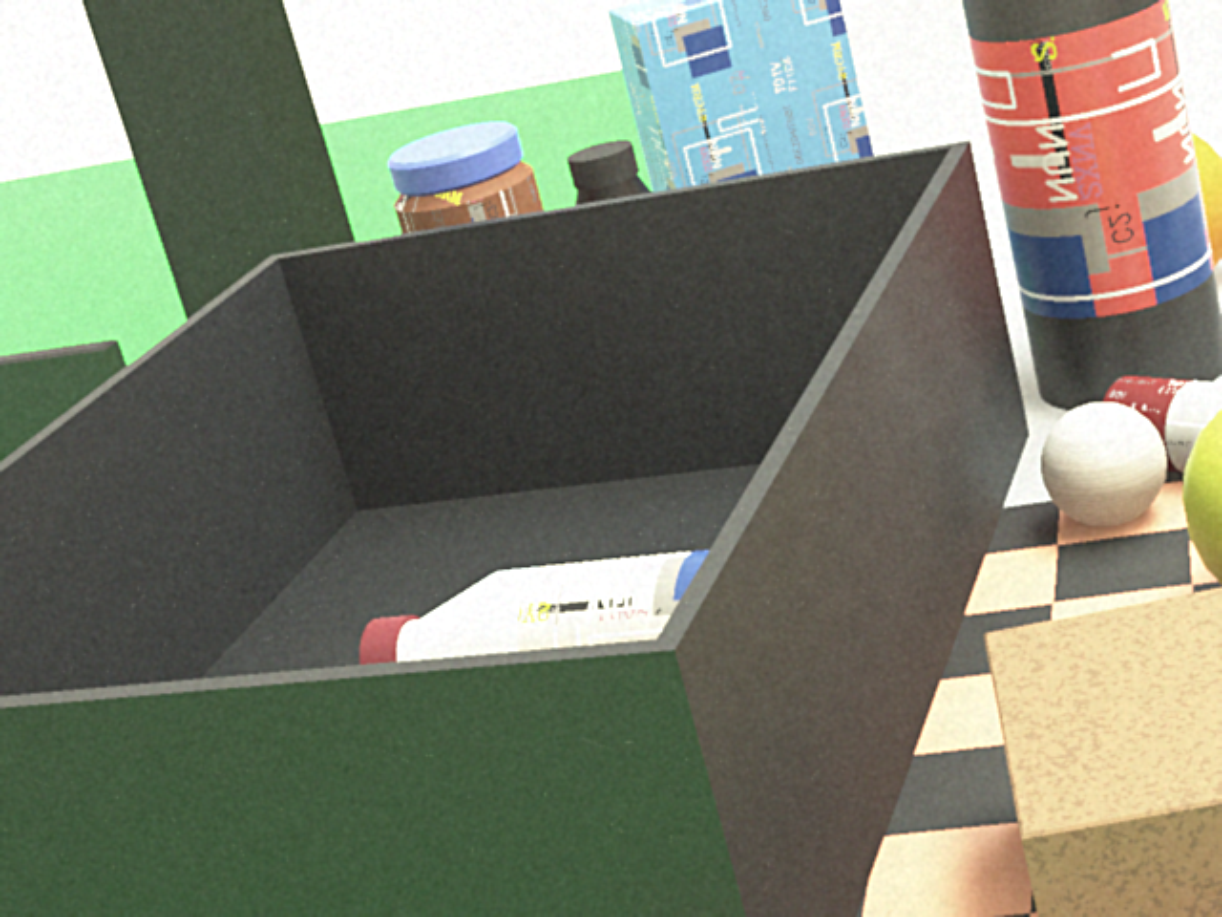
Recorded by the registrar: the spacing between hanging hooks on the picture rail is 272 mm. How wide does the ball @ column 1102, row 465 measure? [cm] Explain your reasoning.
Distance ≈ 78.3 cm
Edges: (1041, 465), (1165, 465)
Apparent size = 1165 − 1041 = 124 px
Focal length ≈ 2290 px
Physical size = distance × apparent size / focal length = 78.3 × 124 / 2290 = 4.2 cm
